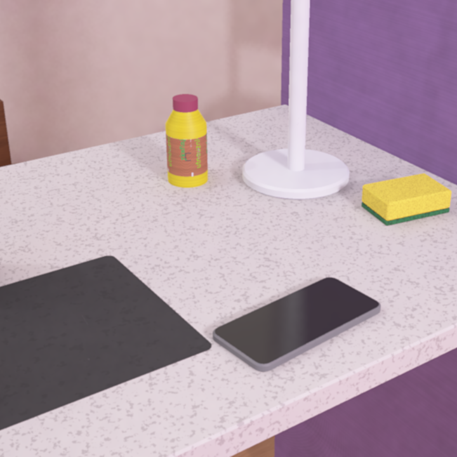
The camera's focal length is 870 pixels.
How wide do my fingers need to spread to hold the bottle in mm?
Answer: 48 mm
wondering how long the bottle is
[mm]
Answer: 113 mm
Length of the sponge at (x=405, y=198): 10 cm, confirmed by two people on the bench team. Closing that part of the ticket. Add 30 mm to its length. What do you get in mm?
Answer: 130 mm
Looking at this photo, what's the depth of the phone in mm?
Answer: 760 mm
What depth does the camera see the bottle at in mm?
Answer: 997 mm
